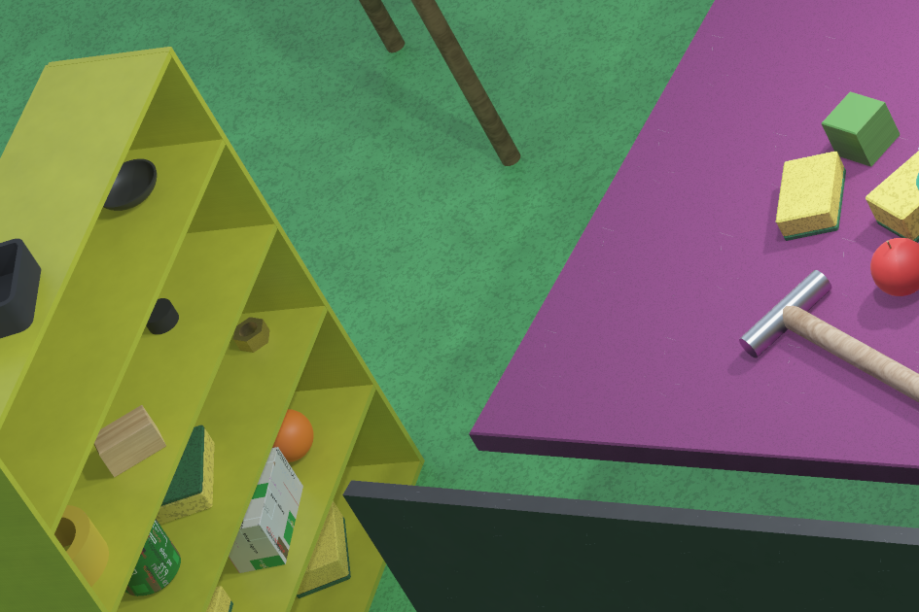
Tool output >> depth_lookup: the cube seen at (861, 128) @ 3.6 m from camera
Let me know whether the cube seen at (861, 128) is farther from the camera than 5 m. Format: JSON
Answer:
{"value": false}
